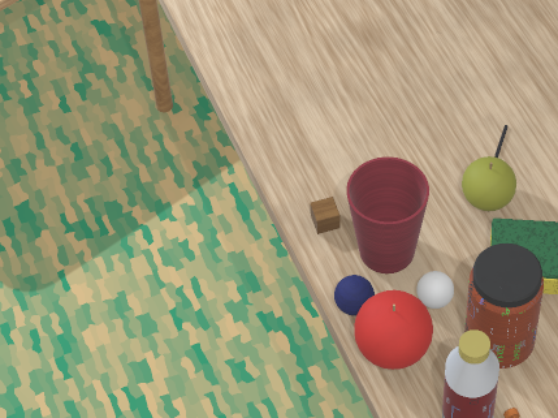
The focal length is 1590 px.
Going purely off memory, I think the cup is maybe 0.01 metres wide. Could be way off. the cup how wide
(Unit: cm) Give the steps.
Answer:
Distance ≈ 164.5 cm
Opposite edges: (351, 215), (423, 215)
Apparent size = 423 - 351 = 72 px
Physical size = distance · apparent size / focal length = 164.5 · 72 / 1590 = 7.4 cm
